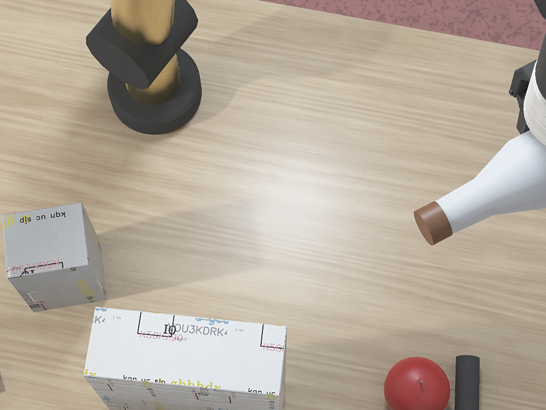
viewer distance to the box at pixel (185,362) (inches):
35.5
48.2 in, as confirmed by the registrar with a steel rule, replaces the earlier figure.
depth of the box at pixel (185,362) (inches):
48.2
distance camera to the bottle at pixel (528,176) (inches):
42.9
